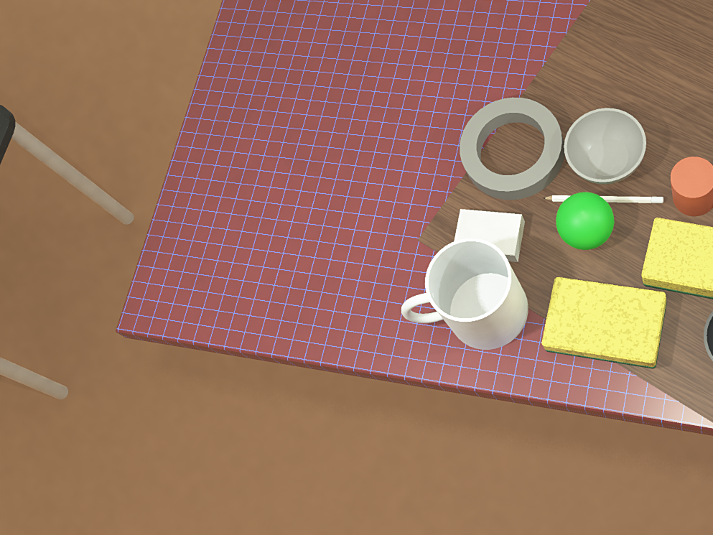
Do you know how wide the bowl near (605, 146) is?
0.085 metres
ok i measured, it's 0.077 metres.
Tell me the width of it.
0.077 metres
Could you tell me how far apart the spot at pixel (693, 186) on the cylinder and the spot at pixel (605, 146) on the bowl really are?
0.115 metres
